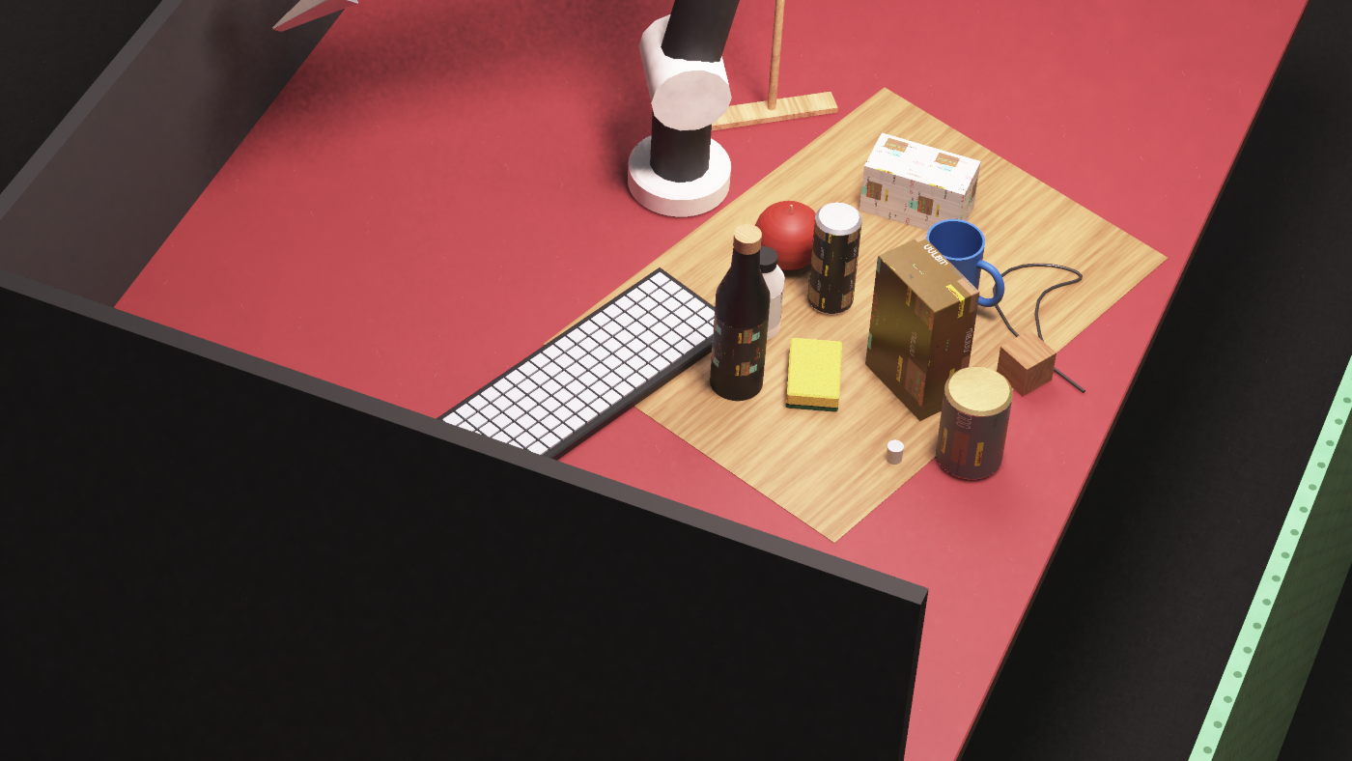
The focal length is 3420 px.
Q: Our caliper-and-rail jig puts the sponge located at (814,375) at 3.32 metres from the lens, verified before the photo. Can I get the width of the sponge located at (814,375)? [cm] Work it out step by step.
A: Distance: about 332.0 cm (your figure)
Edge pixels: (788, 373), (840, 376)
Span in pixels = sqrt((840 - 788)^2 + (376 - 373)^2) = 52 px
Physical span = distance * span in pixels / focal length = 332.0 * 52 / 3420 = 5.0 cm
